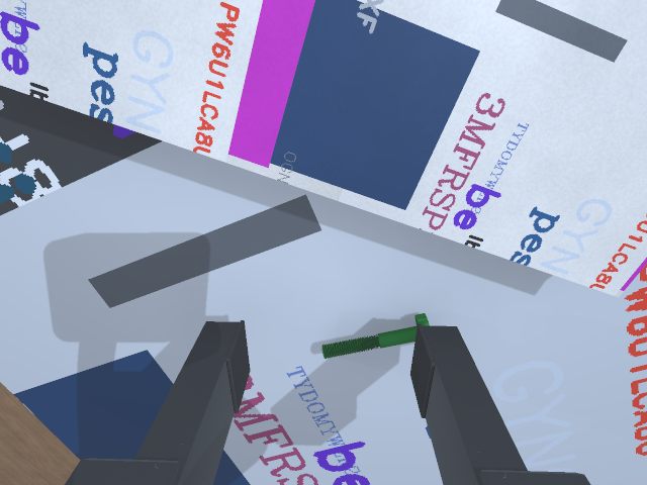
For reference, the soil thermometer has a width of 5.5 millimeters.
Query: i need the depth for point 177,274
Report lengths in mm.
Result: It's about 140 millimeters away.
